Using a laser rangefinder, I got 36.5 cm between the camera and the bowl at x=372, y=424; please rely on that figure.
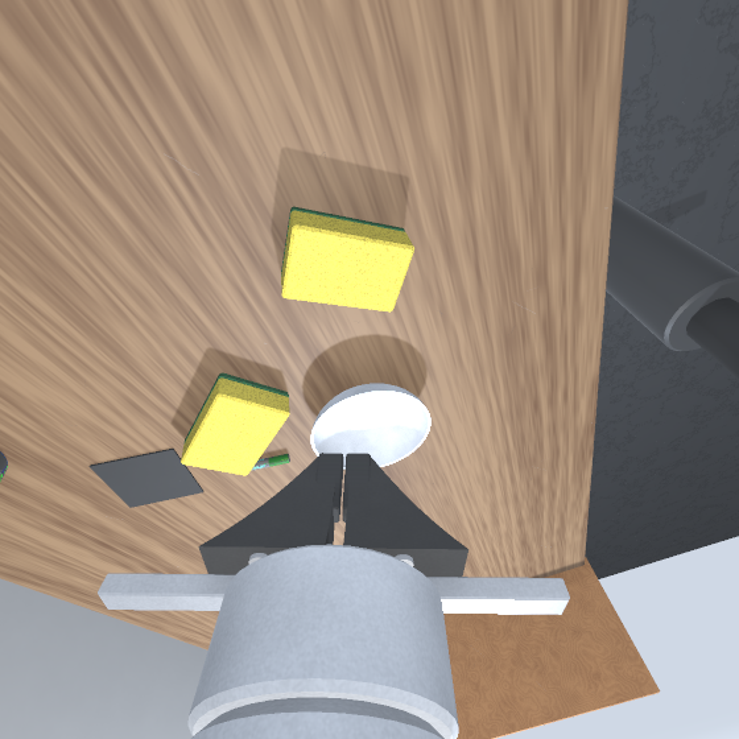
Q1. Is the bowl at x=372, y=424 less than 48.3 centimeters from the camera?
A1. yes

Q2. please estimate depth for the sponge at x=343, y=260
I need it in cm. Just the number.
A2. 23.1

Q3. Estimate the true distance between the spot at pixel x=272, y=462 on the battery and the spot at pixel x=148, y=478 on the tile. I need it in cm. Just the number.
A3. 10.6

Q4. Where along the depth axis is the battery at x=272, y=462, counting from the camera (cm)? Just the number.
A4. 36.9

